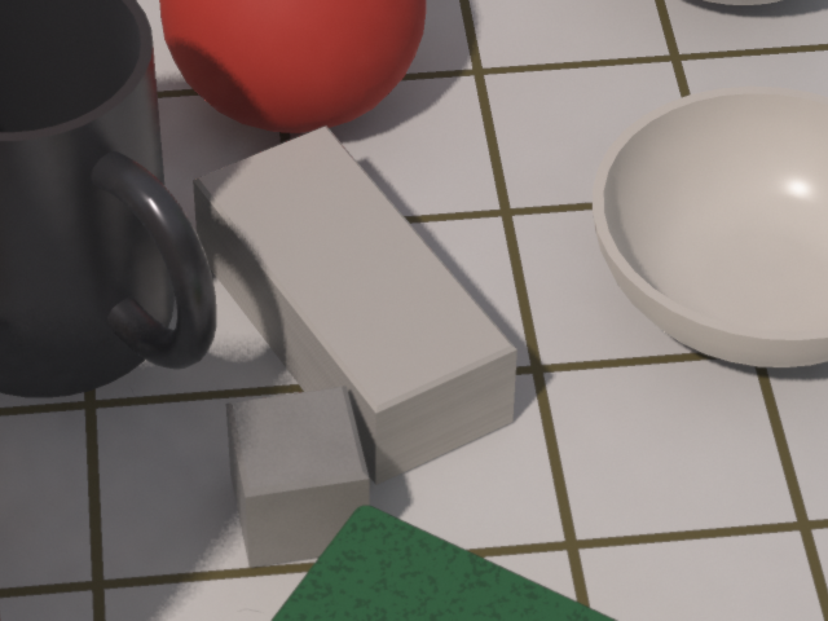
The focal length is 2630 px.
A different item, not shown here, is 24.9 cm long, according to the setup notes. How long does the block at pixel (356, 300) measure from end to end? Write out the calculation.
Distance from the camera ≈ 69.1 cm
Edges: (247, 158), (465, 442)
Size in the image = √((465 − 247)² + (442 − 158)²) = 358 px
Actual size = distance from the camera × size in the image / focal length = 69.1 × 358 / 2630 = 9.4 cm
